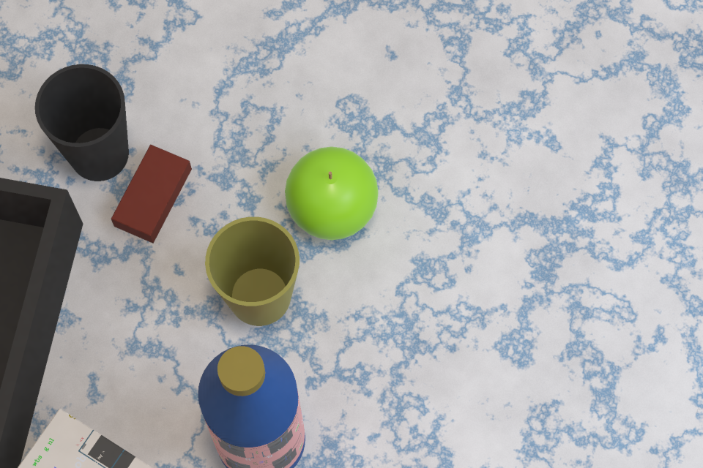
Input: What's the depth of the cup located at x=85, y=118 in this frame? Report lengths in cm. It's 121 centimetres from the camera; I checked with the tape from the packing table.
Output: 121
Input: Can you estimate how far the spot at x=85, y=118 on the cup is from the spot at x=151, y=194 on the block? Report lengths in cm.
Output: 7.2
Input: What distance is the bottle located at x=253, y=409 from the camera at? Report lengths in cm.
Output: 100.9
